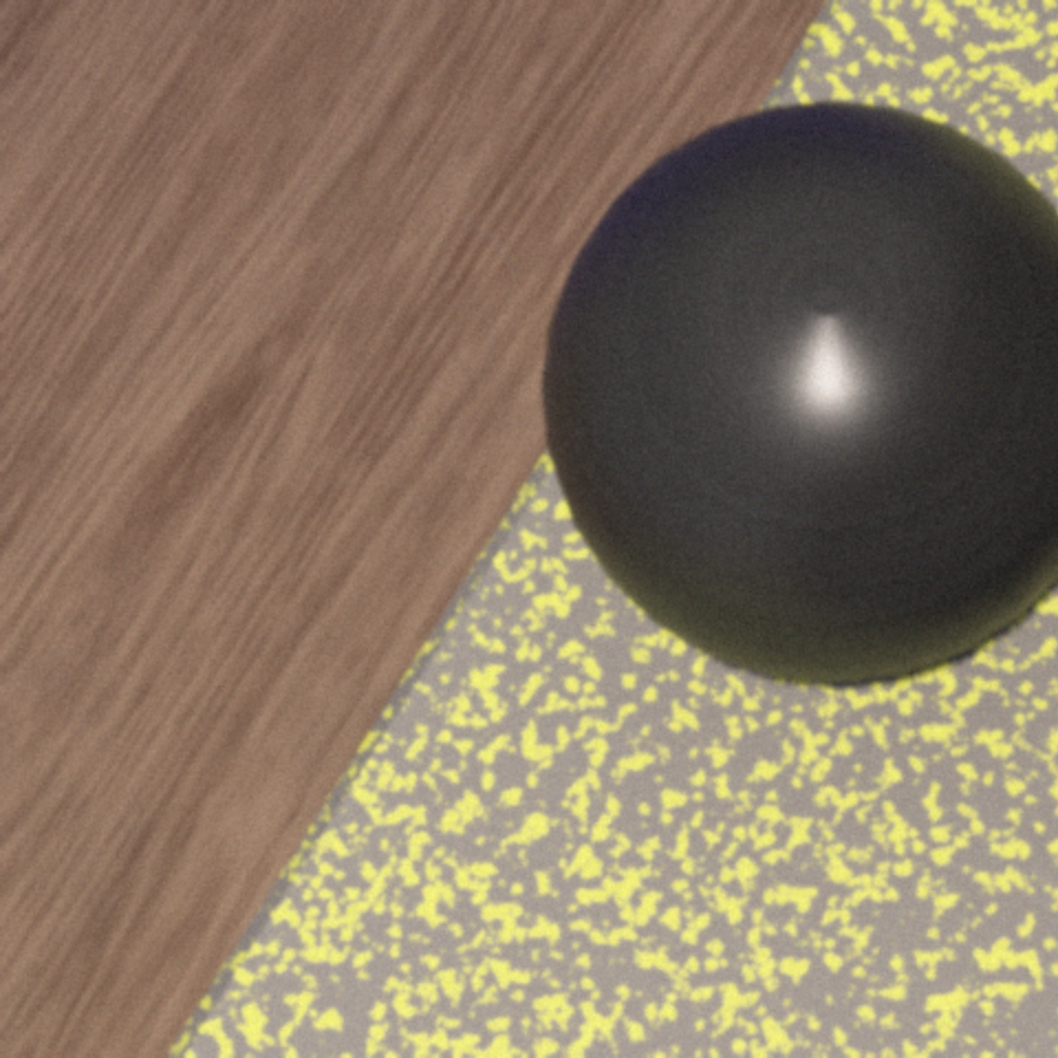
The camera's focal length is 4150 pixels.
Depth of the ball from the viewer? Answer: ~40.1 centimeters
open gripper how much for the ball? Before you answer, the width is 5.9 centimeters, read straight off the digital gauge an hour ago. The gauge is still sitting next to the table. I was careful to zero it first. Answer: 5.9 centimeters
